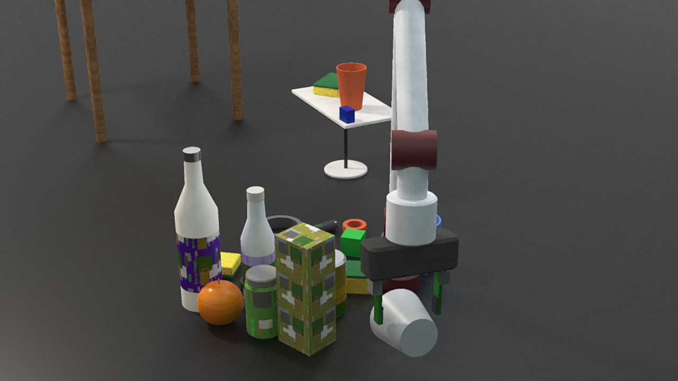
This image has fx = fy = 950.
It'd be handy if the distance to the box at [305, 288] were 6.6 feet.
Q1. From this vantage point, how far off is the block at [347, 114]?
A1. 6.9 feet.

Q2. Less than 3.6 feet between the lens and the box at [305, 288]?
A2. Nope.

